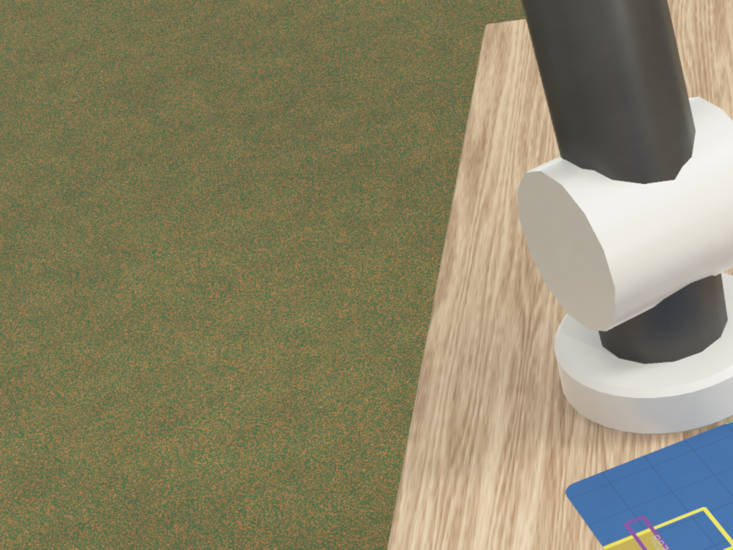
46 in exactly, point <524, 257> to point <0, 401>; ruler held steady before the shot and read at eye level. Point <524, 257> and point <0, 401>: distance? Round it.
46 in
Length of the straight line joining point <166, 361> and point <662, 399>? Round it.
Approx. 50 in
